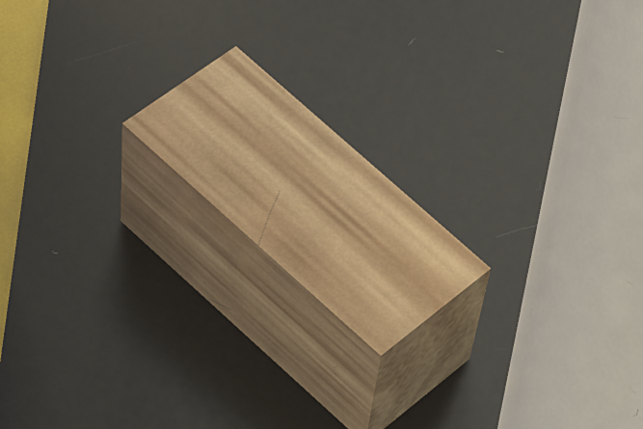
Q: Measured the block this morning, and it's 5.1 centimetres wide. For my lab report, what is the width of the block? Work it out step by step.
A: Real size ≈ 5.1 cm (as stated)
No estimate is needed, so the answer is 5.1 cm.
